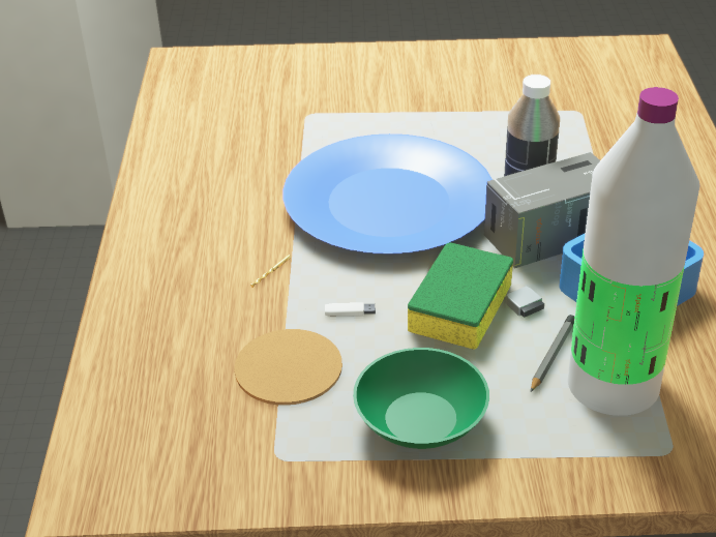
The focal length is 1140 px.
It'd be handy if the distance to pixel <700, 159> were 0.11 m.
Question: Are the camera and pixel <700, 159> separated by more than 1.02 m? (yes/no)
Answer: Yes

